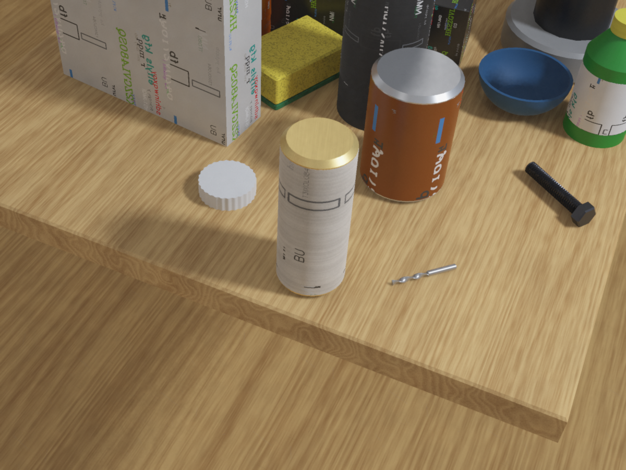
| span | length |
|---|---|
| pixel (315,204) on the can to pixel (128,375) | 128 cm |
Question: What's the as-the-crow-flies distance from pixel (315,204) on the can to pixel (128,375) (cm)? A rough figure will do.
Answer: 128 cm

